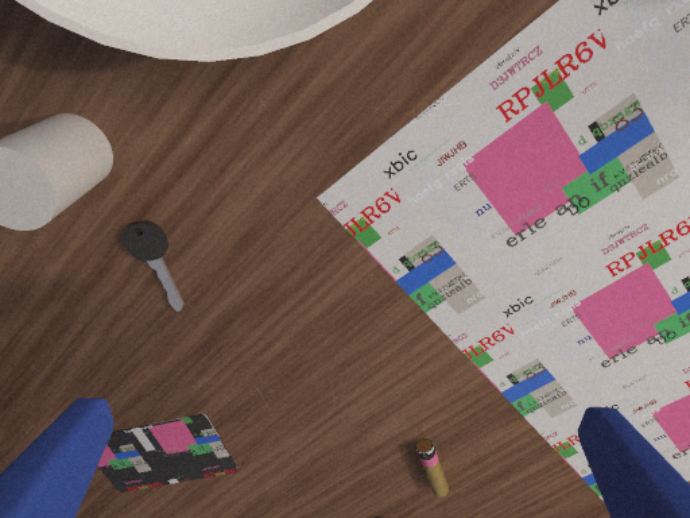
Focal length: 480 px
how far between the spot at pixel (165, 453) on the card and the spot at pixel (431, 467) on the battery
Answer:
About 16.5 cm.
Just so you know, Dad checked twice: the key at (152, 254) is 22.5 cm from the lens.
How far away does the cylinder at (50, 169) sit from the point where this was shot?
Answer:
About 16.4 cm.
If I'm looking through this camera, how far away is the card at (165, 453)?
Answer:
About 29.9 cm.
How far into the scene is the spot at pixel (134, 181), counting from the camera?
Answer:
About 21 cm.
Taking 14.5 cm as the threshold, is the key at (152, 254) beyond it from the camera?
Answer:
Yep.
